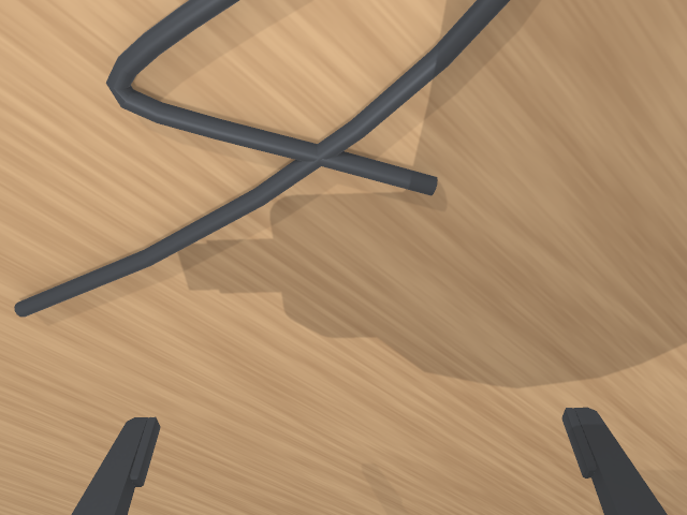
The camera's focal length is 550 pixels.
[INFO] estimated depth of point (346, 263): 183 mm
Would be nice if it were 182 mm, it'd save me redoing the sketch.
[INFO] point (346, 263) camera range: 183 mm
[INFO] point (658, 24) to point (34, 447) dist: 296 mm
